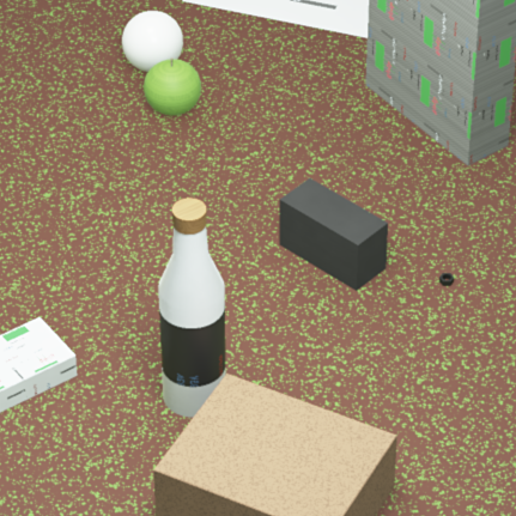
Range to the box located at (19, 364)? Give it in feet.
around 7.5 feet
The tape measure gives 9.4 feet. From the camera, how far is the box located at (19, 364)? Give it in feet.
9.4 feet
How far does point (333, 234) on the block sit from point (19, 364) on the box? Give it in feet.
around 1.4 feet
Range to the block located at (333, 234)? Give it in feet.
around 9.8 feet
